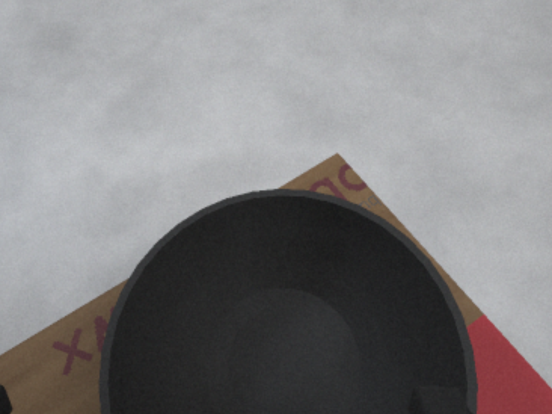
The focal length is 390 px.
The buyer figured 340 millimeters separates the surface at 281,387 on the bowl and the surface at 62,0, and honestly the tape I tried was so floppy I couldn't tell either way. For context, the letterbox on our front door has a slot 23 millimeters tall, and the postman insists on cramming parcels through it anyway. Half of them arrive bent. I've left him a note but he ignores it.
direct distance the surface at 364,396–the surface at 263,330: 48 millimeters
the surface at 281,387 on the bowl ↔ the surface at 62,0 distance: 298 millimeters
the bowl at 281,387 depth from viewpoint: 158 millimeters
